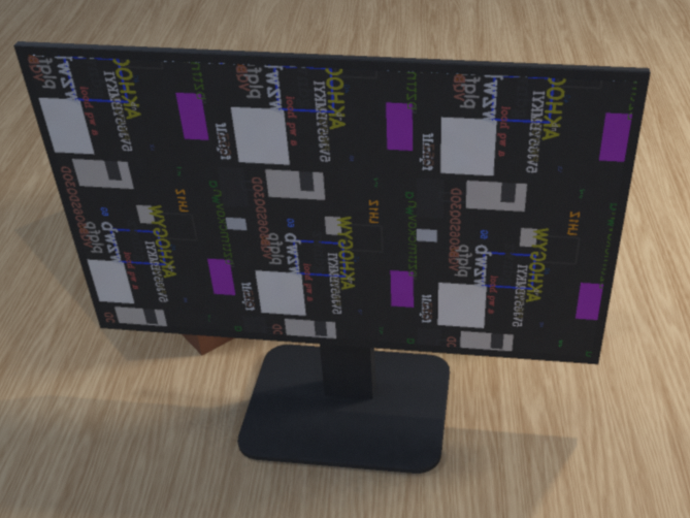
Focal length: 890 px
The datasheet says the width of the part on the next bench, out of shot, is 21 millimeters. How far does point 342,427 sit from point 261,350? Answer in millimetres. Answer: ~168 millimeters.
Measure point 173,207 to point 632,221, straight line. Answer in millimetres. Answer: ~691 millimeters.
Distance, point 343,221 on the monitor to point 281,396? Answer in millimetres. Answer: ~267 millimeters.
